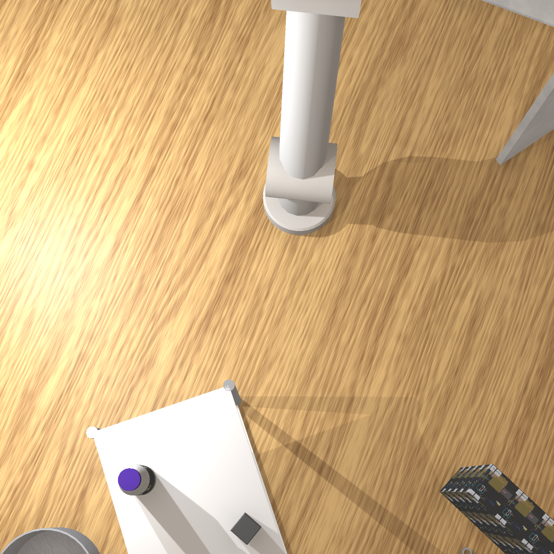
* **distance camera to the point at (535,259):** 171 cm
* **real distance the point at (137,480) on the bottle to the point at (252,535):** 20 cm
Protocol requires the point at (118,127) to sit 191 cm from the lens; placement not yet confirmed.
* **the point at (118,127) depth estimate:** 177 cm
